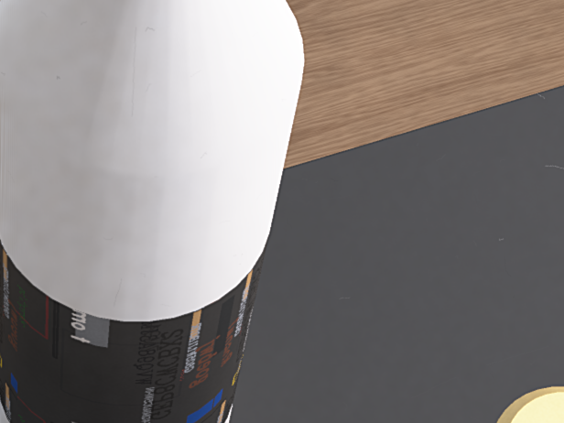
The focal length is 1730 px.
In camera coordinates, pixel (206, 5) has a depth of 44cm.
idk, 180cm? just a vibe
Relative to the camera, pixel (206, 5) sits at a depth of 44cm.
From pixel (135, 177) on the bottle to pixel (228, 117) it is 3cm.
